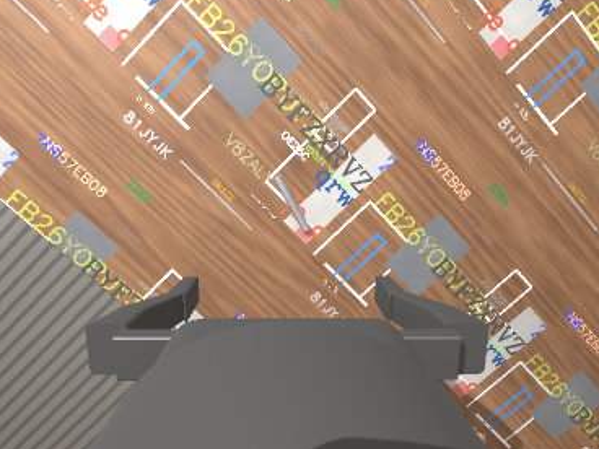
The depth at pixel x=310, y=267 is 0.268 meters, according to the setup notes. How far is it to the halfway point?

0.134 meters

